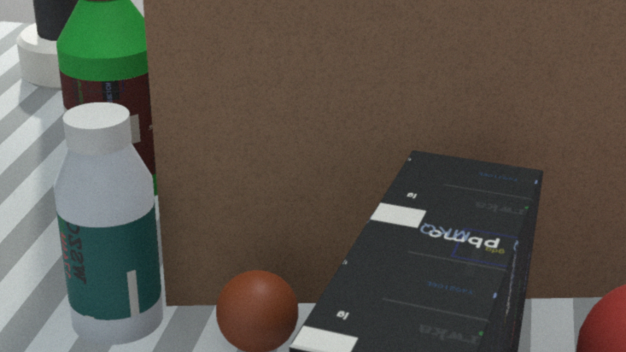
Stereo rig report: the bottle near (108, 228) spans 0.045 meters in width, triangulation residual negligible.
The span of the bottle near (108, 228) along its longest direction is 0.119 meters.
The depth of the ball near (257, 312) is 0.463 meters.
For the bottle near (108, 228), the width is 0.045 meters.
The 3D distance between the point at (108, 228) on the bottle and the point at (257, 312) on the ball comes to 0.079 meters.
